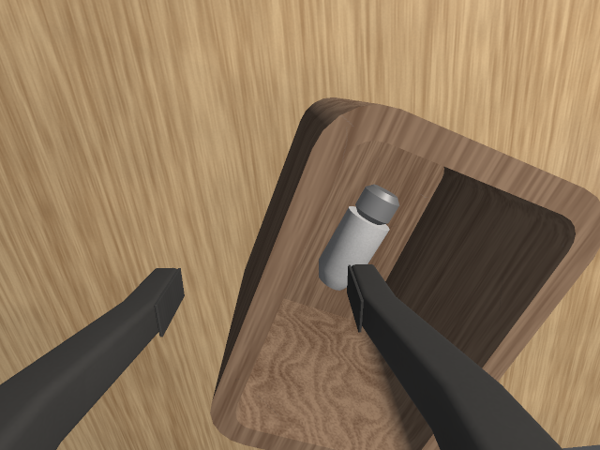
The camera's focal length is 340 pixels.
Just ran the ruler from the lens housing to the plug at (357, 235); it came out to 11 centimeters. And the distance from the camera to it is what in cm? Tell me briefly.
11 centimetres.

